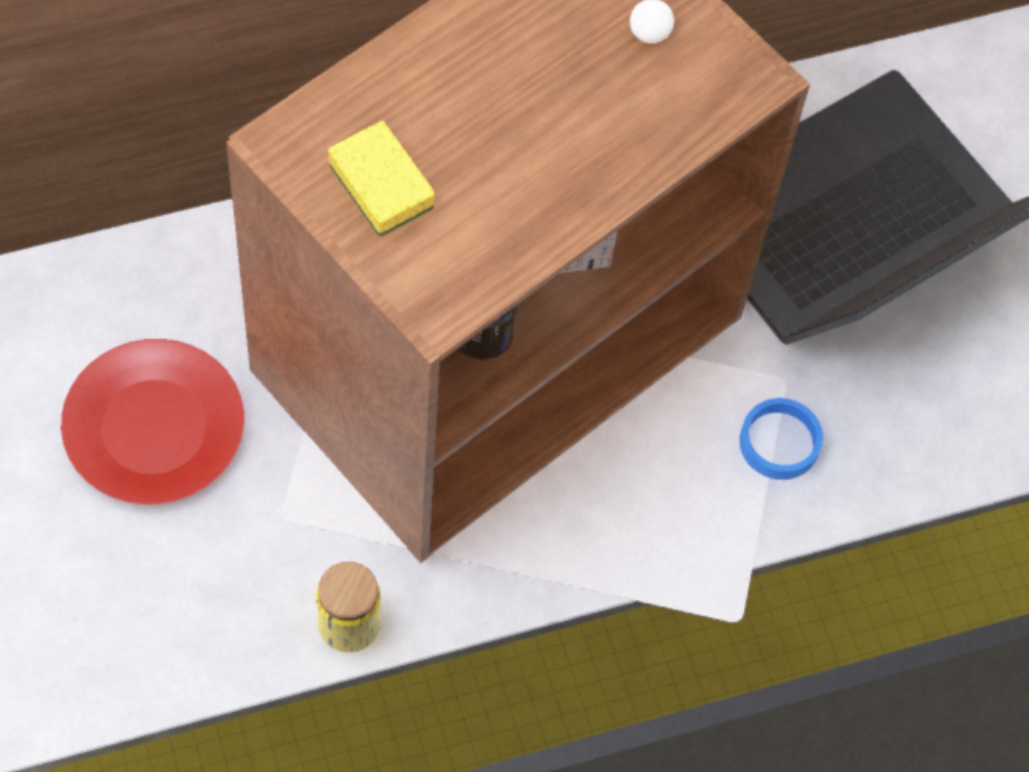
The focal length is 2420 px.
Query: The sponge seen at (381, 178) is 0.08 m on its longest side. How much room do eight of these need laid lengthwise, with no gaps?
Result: 0.64 m
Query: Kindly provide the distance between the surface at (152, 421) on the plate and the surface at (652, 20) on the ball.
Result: Approximately 0.61 m
